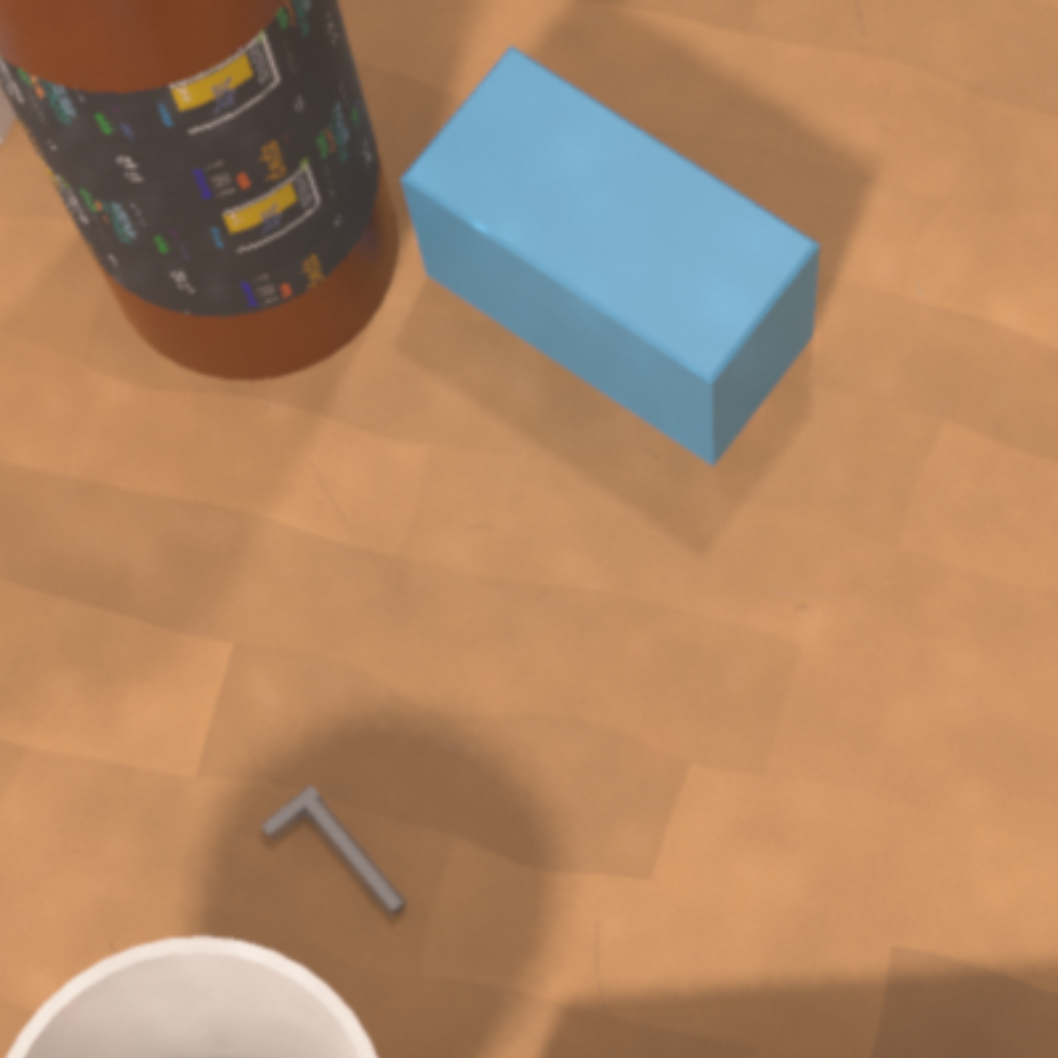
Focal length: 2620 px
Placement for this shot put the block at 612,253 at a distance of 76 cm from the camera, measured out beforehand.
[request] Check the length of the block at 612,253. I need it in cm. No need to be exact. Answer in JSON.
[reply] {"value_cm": 13}
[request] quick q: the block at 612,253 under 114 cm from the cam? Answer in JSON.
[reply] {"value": true}
